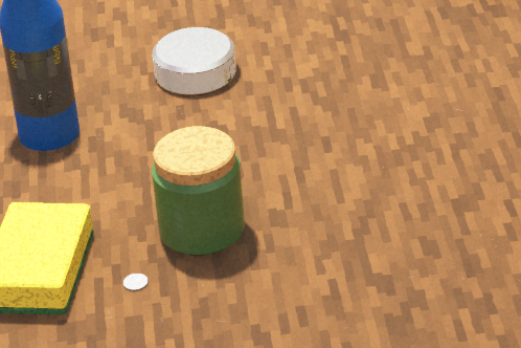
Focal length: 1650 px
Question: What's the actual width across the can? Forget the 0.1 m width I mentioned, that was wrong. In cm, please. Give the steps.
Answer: Distance ≈ 169.9 cm
Opposite edges: (153, 61), (234, 61)
Apparent size = 234 - 153 = 81 px
Actual size = distance · apparent size / focal length = 169.9 · 81 / 1650 = 8.3 cm
